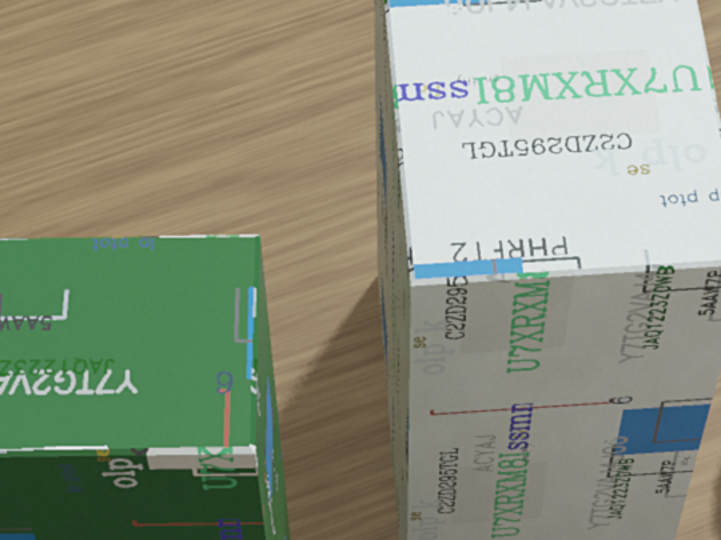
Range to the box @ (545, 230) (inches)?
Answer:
about 14.7 inches
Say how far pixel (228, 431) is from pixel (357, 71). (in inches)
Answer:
about 10.8 inches
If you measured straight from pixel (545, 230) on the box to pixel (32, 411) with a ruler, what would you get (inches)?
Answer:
about 3.9 inches
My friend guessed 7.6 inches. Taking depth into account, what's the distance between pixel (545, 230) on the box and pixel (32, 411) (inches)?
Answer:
about 3.9 inches
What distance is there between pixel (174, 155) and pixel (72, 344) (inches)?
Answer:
about 9.6 inches
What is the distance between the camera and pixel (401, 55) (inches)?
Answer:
about 15.5 inches
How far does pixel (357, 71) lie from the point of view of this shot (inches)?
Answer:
about 23.2 inches
